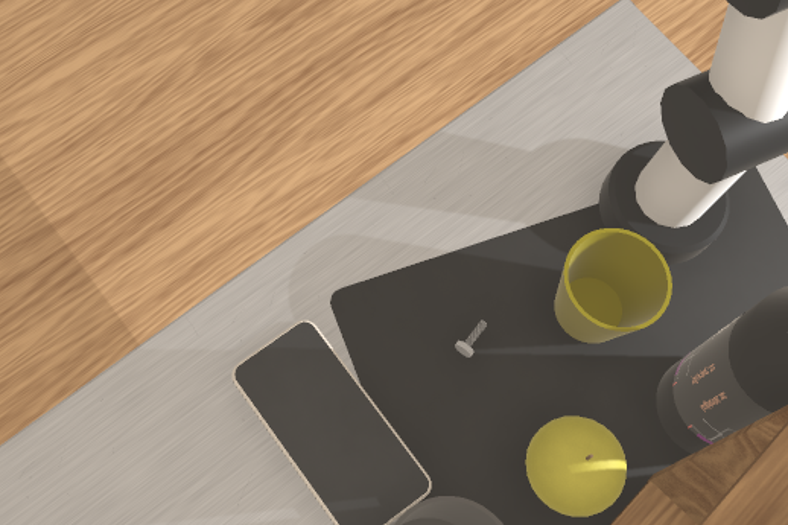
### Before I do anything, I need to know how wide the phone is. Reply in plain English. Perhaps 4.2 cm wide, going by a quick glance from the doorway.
The true width of the phone is 7.5 cm.

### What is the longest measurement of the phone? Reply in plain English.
The true length of the phone, not its pixel size, is 15.4 cm.

